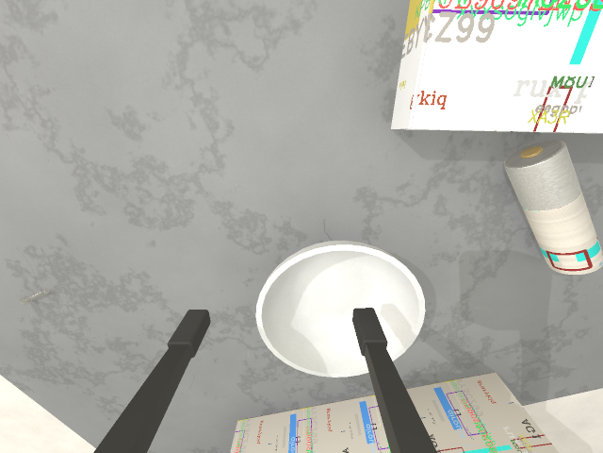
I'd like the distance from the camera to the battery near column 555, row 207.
108 millimeters
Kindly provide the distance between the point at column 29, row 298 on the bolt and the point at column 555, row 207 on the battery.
301 millimeters
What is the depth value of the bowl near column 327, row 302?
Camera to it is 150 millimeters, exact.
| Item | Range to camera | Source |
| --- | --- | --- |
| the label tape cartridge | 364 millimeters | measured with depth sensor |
150 millimeters
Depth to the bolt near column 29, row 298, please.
153 millimeters
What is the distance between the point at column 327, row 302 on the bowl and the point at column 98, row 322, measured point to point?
160 millimeters
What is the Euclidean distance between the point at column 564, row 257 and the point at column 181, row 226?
205 millimeters
